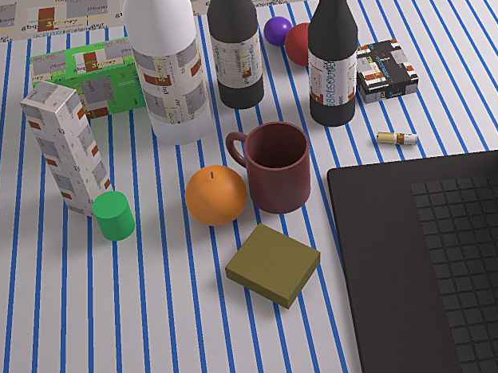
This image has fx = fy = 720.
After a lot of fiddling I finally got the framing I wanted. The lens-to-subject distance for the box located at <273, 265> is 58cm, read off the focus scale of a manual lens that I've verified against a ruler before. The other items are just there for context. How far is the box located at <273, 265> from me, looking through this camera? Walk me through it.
Distance: about 58.0 cm (as stated)
There's nothing to calculate: the depth is 58.0 cm.
